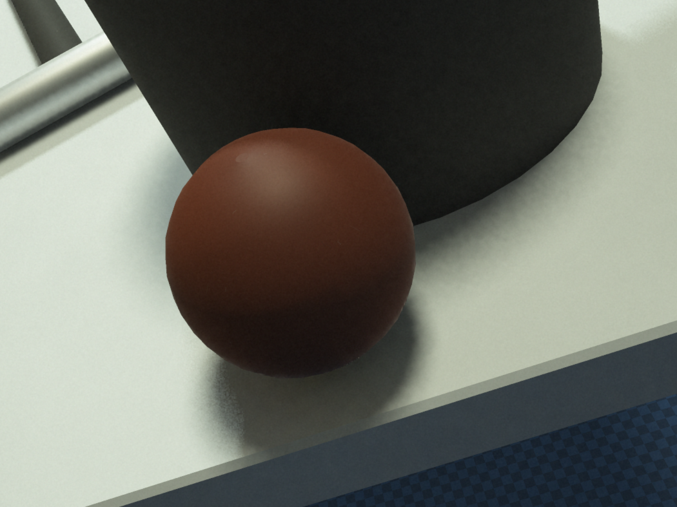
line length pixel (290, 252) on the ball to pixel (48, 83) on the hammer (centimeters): 25.5
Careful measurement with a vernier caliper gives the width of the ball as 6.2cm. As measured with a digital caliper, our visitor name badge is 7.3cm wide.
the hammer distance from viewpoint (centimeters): 38.2
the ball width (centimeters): 6.2
